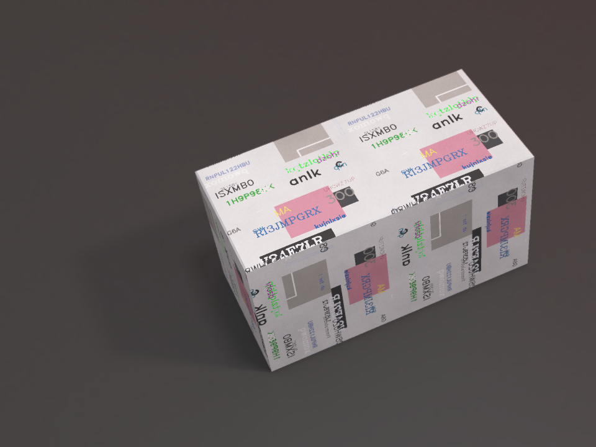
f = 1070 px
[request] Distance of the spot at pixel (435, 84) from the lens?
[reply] Around 47.7 cm
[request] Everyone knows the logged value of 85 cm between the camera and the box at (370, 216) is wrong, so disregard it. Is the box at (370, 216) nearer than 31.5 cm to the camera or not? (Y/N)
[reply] N
